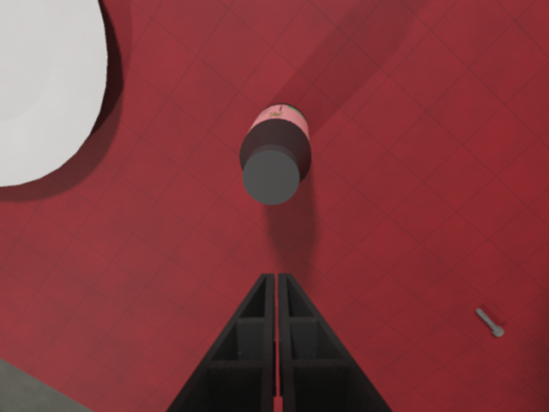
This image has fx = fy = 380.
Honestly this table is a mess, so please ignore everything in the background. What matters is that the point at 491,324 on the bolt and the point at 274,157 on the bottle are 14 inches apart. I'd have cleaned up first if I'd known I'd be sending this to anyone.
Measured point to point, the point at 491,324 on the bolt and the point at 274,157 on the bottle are 14 inches apart.
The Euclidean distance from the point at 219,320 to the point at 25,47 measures 13.4 inches.
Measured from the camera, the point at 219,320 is 17.7 inches away.
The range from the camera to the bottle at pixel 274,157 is 8.5 inches.
